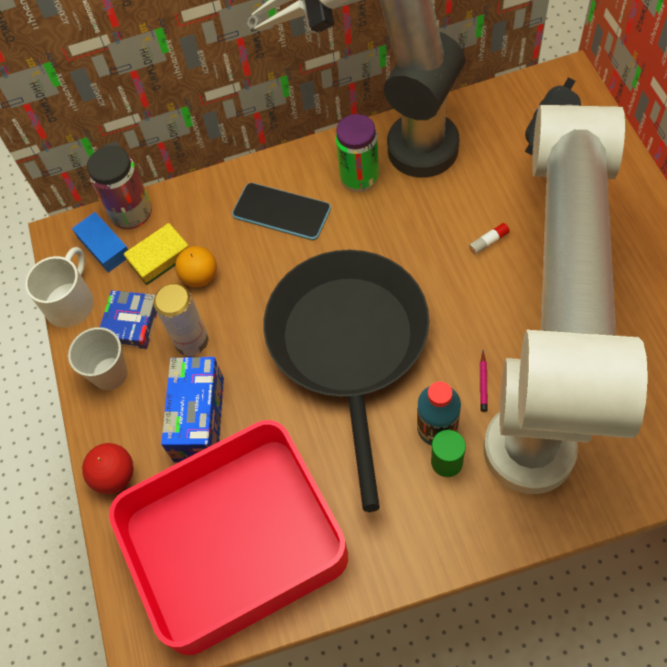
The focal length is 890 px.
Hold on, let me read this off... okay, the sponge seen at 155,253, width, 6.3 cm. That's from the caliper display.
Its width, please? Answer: 6.3 cm
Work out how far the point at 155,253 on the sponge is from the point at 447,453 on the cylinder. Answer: around 55.2 cm
